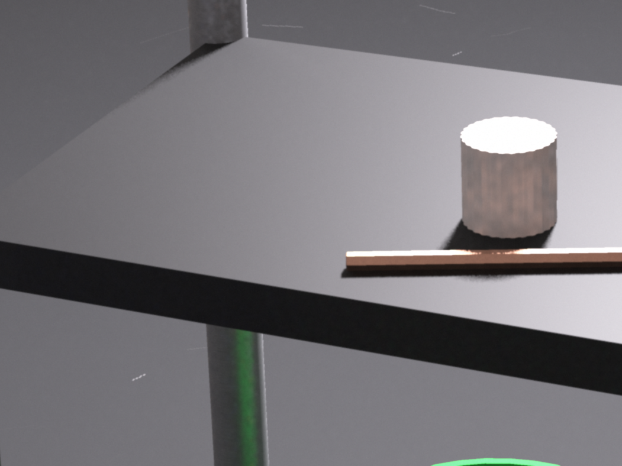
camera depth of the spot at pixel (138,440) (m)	1.209
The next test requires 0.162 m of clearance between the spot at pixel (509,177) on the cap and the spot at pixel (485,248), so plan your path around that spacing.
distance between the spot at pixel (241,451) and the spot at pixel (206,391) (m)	0.203
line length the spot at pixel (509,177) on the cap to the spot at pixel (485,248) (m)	0.02
